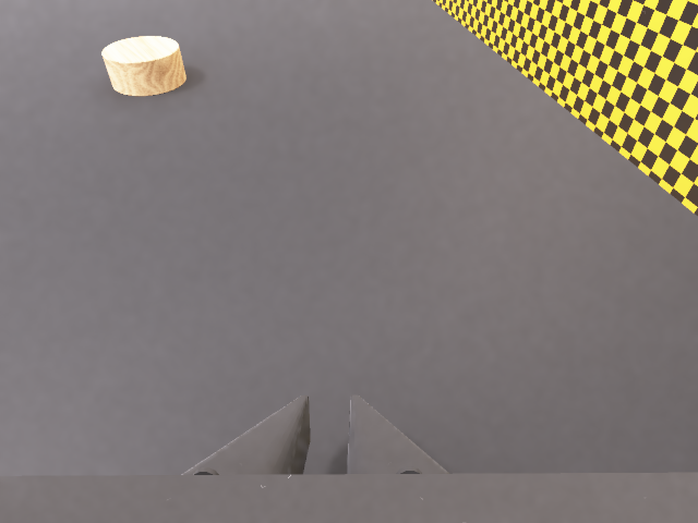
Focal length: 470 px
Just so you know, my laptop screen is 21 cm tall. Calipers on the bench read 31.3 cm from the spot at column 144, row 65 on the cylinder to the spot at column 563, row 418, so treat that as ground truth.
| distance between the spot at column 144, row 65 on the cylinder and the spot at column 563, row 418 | 31.3 cm. |
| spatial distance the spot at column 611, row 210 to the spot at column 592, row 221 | 1.5 cm. |
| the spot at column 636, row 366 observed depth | 16.7 cm. |
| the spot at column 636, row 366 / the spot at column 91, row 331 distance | 19.8 cm. |
